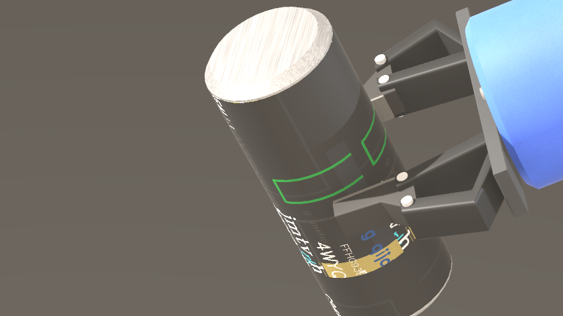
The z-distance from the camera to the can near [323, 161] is 1013 millimeters.
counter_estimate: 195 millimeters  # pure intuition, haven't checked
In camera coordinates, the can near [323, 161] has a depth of 1013 millimeters.
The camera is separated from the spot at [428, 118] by 2428 millimeters.
